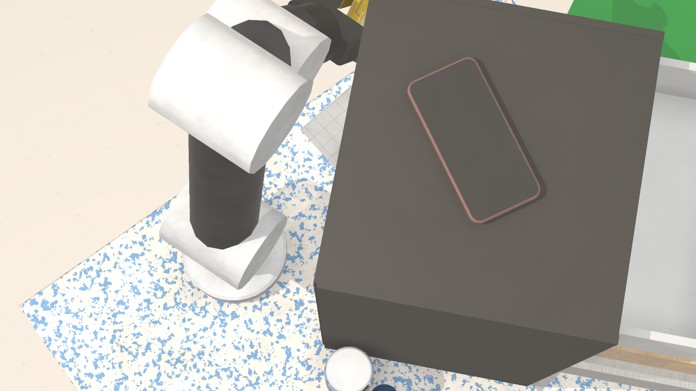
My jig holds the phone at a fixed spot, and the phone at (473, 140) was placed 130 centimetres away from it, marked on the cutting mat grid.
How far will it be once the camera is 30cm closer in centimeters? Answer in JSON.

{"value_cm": 100}

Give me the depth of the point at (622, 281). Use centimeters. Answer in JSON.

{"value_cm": 128}

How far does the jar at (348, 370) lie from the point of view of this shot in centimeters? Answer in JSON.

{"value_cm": 174}

